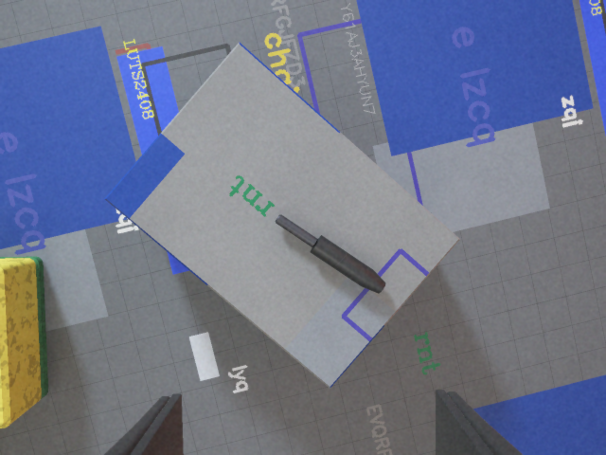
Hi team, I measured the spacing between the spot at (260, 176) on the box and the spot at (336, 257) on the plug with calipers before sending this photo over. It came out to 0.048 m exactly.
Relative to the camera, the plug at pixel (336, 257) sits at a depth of 0.196 m.
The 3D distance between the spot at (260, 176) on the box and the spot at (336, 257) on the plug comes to 0.048 m.
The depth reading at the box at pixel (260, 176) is 0.201 m.
